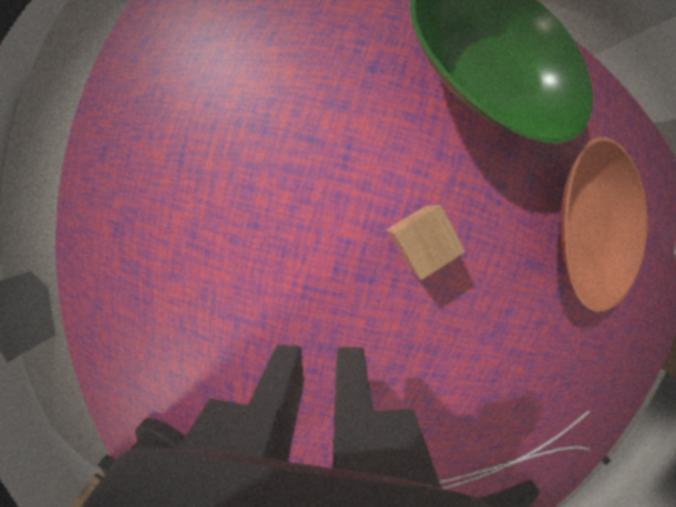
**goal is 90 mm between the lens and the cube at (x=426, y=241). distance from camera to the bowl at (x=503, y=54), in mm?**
124 mm or so.

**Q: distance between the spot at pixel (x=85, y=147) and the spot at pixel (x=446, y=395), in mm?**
I'd say 398 mm.

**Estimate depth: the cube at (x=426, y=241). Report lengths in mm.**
Maybe 126 mm.

